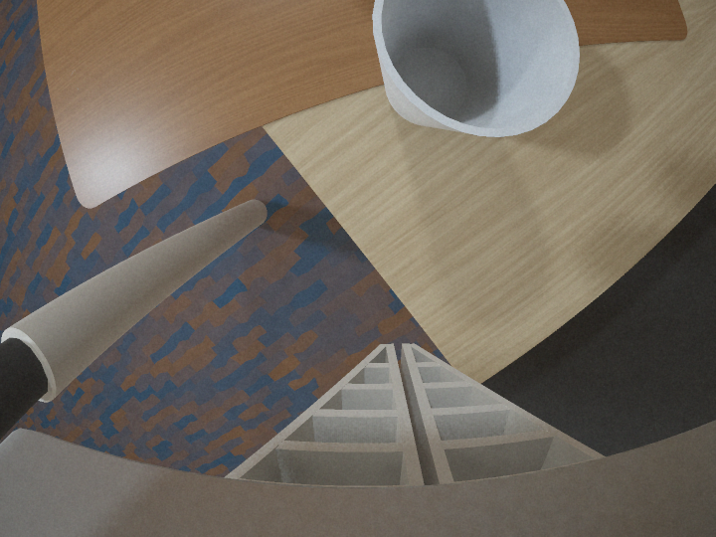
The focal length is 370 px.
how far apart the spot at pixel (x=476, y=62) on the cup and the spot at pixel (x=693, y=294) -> 0.406 m.
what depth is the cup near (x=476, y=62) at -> 0.186 m.
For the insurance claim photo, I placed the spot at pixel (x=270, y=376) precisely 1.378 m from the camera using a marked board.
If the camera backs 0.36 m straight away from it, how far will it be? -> 1.738 m.
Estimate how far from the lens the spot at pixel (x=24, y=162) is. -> 1.101 m.
